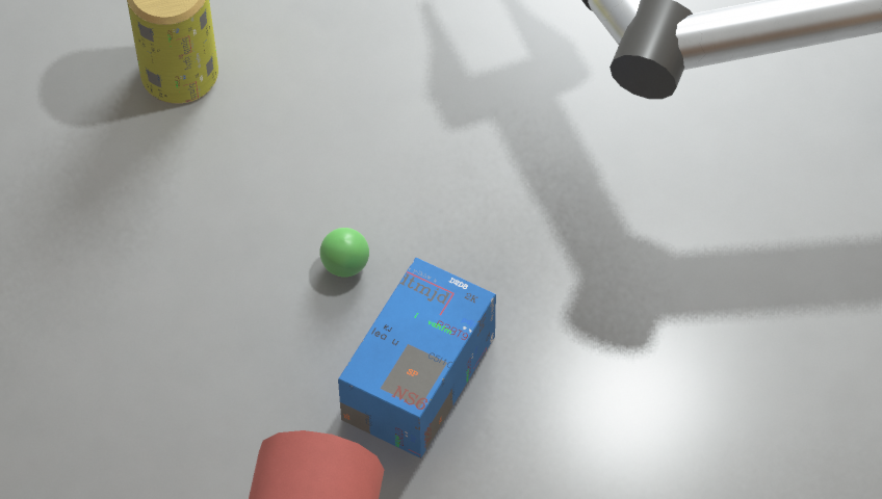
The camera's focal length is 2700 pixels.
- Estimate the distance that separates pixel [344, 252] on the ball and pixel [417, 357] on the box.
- 0.13 m
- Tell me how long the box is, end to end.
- 0.14 m
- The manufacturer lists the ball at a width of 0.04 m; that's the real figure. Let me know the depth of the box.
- 2.16 m
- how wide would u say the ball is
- 0.04 m
